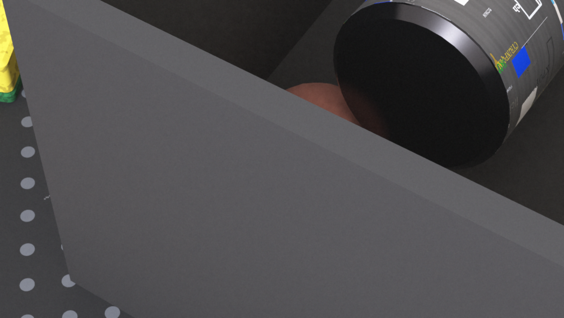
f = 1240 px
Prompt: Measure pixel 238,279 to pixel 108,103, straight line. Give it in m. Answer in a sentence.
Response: My estimate is 0.079m.

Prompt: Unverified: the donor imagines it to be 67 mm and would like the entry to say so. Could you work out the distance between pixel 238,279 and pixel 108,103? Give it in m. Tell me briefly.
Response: Estimated: 0.079m.

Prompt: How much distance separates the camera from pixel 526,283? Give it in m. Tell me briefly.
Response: About 0.33m.

